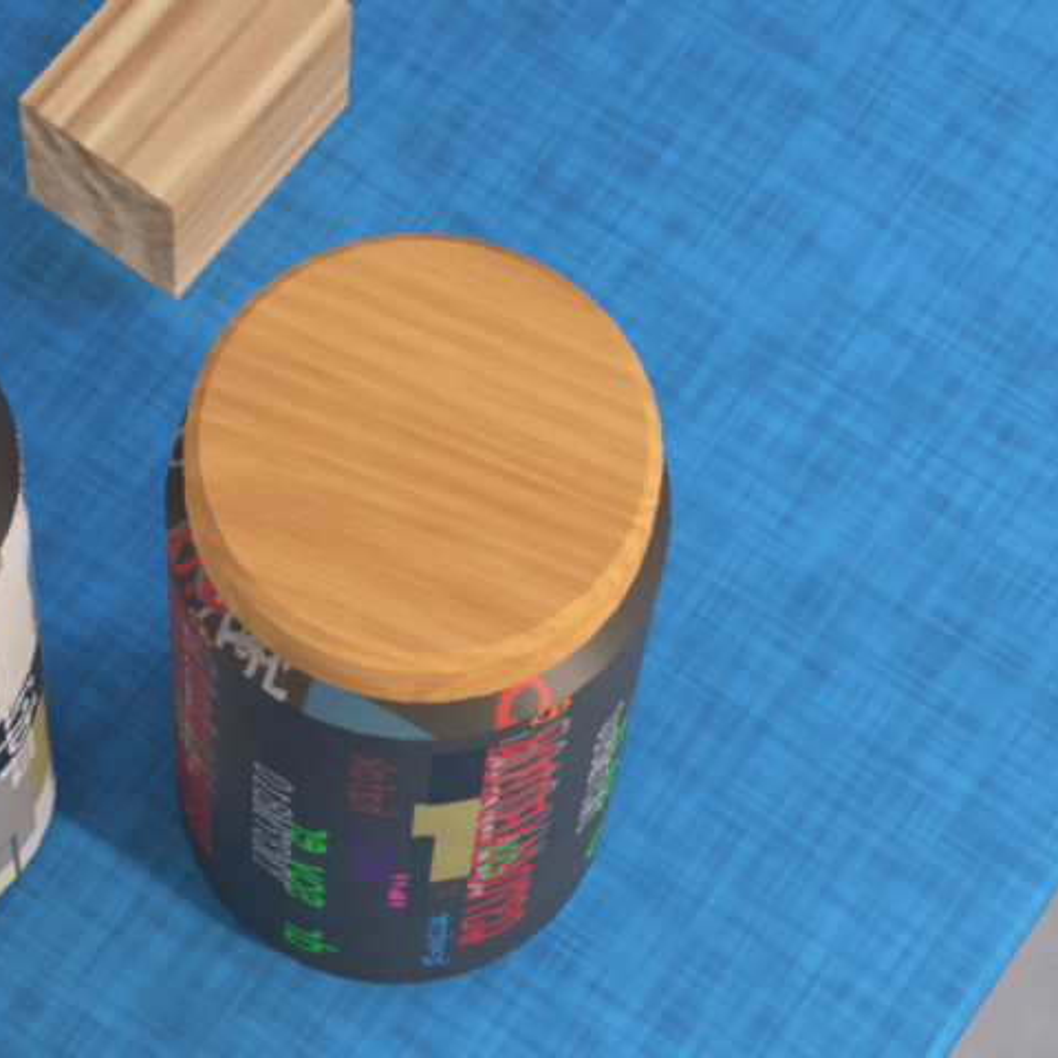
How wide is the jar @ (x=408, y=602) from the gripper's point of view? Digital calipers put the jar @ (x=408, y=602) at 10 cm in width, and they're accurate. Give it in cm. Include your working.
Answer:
Physical size = 10.0 cm, as given
Answer: 10.0 cm
